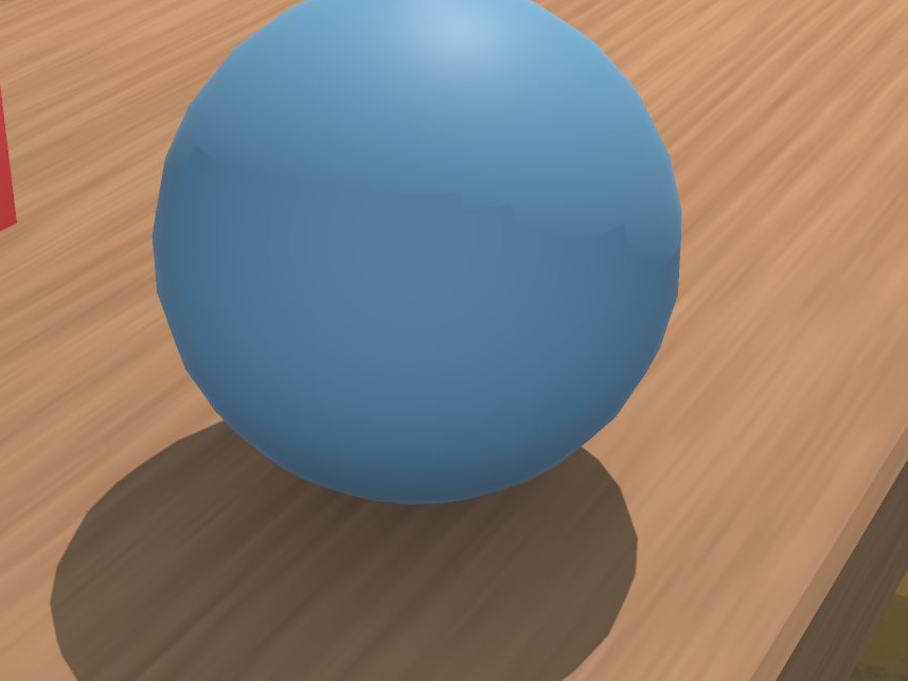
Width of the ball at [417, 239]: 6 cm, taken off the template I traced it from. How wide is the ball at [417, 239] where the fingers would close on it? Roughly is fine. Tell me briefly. 6 cm wide.
